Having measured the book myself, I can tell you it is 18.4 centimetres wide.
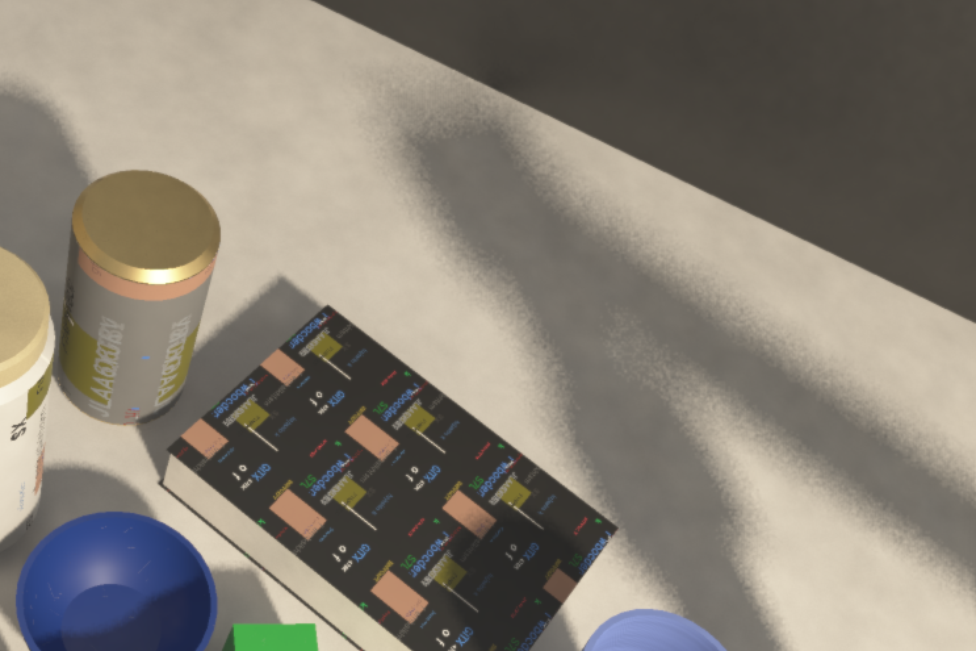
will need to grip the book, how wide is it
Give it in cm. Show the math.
True span ≈ 18.4 cm (given)
There's nothing to calculate: the width is 18.4 cm.
